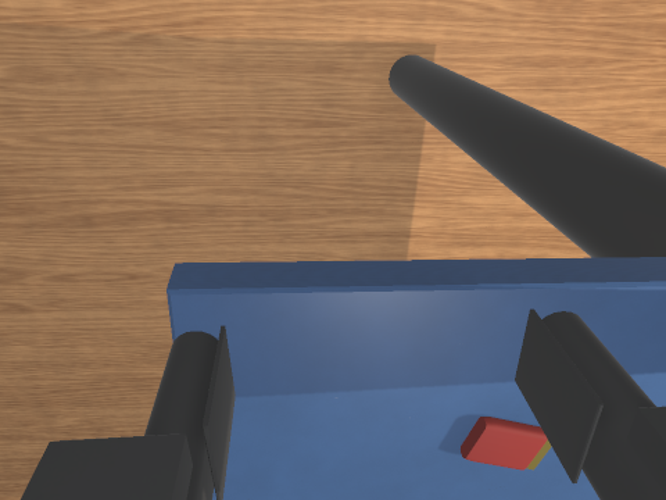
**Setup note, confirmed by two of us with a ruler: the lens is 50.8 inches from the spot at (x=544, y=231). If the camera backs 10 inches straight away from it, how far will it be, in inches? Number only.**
60.8

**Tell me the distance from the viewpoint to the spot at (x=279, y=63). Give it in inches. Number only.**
40.3

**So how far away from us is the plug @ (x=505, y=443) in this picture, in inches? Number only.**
11.7

